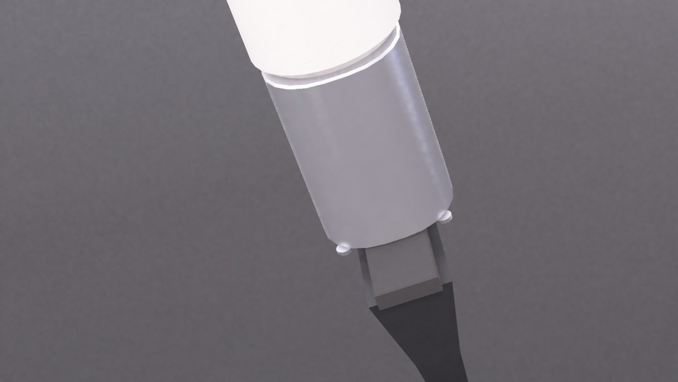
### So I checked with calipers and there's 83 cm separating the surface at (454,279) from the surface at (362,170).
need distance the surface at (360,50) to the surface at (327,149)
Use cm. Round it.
4 cm

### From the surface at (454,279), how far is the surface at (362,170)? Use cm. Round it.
83 cm

